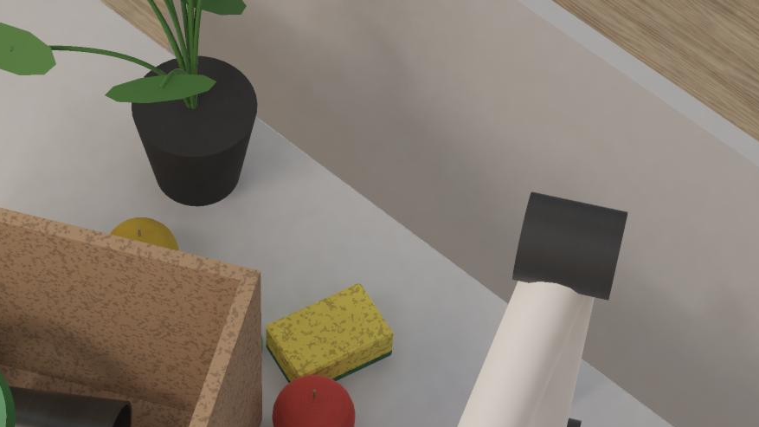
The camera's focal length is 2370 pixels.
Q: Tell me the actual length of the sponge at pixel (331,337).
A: 0.09 m
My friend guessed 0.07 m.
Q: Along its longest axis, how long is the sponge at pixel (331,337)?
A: 0.09 m
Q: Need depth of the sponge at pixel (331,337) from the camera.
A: 1.92 m
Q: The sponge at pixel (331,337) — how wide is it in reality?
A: 0.06 m
